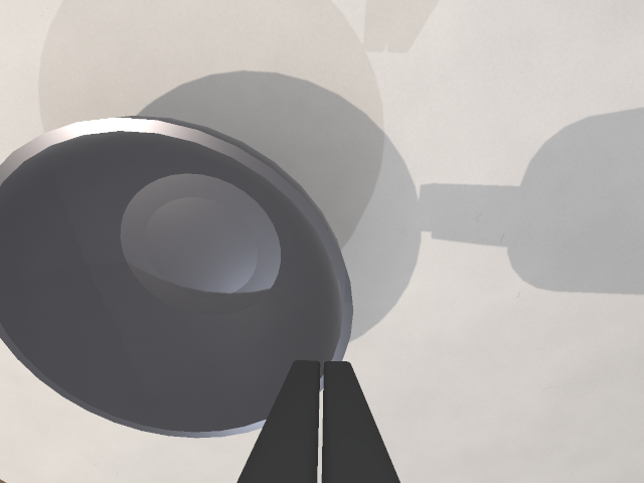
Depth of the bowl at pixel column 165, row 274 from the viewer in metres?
0.159 metres
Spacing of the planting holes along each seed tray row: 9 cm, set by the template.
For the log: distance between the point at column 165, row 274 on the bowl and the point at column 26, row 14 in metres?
0.09 metres
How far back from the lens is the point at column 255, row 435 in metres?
0.204 metres
